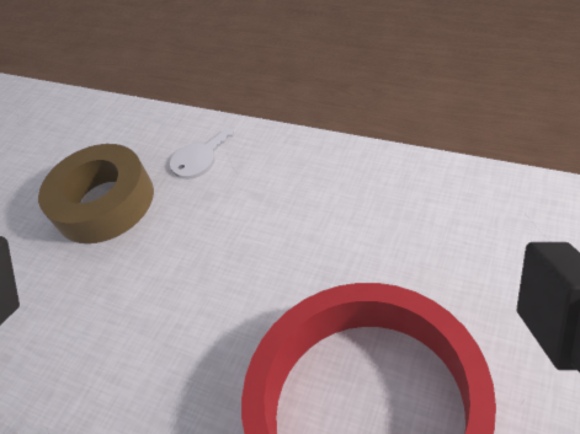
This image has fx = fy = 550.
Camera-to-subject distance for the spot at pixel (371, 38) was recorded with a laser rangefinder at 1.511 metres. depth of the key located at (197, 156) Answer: 0.329 metres
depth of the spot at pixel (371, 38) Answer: 1.511 metres
